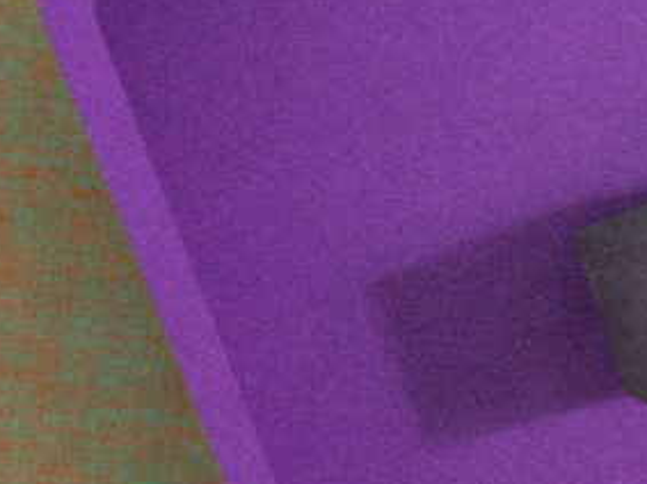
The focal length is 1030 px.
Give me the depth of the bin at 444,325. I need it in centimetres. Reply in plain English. About 20 cm from the camera.
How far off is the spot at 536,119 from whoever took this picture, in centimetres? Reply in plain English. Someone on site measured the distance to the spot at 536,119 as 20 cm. The stated value is 20 cm.
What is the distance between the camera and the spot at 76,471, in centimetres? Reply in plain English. That's 19 cm.
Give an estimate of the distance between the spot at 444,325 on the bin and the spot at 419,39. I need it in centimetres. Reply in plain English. It comes to 5 cm.
